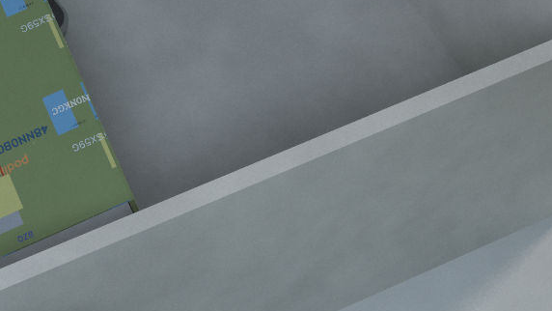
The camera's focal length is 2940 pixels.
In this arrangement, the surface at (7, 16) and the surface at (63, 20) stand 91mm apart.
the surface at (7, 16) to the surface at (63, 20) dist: 91mm
